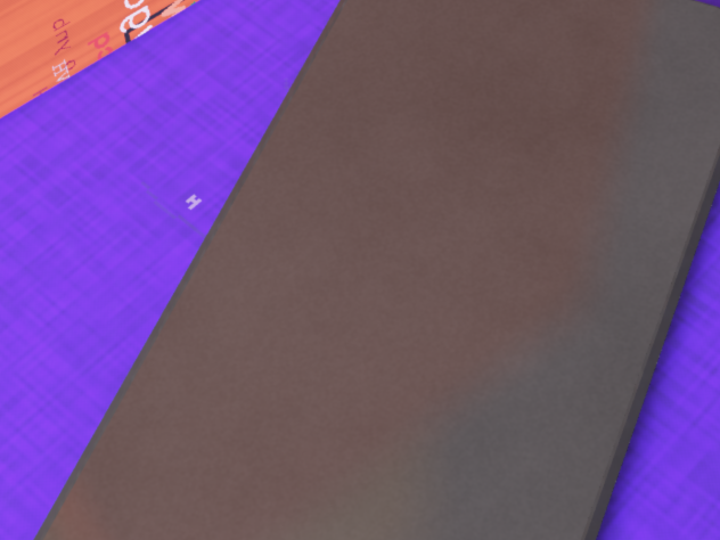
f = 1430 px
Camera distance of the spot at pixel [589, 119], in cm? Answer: 24.7
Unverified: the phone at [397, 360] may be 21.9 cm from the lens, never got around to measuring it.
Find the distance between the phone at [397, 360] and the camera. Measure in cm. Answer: 22.1
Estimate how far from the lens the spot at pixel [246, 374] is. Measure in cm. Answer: 22
